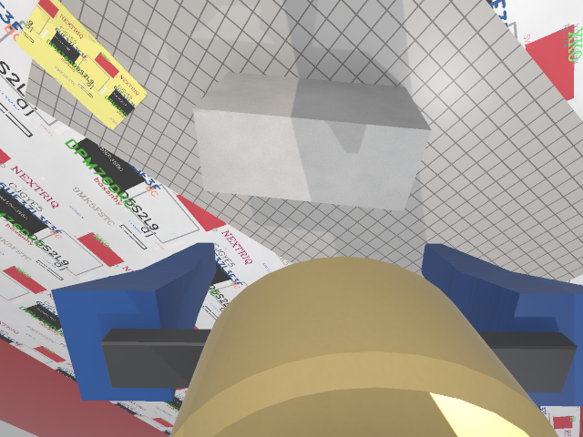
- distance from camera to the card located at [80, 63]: 25 cm
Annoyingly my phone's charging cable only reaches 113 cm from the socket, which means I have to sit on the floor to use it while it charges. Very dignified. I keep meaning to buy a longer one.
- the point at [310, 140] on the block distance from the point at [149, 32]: 15 cm
